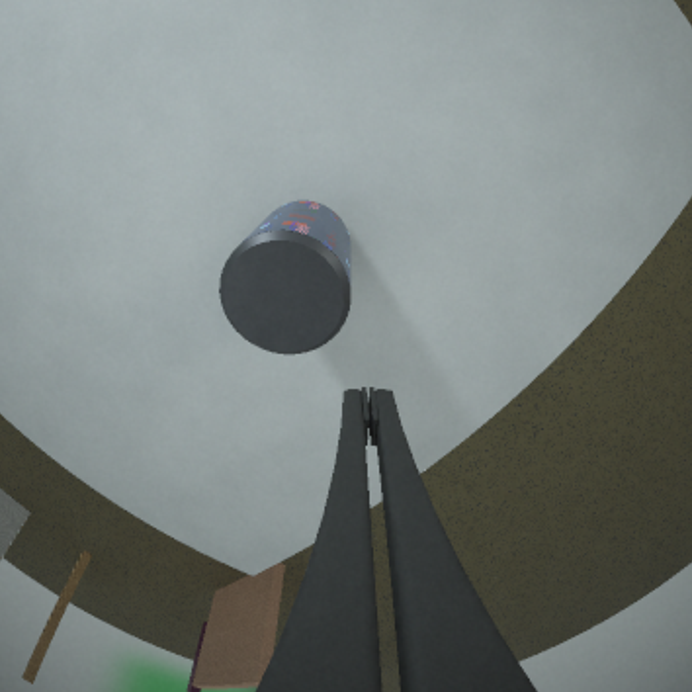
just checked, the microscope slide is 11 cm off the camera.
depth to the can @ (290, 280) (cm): 20.3
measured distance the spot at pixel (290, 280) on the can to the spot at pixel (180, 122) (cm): 17.7
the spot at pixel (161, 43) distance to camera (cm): 21.8
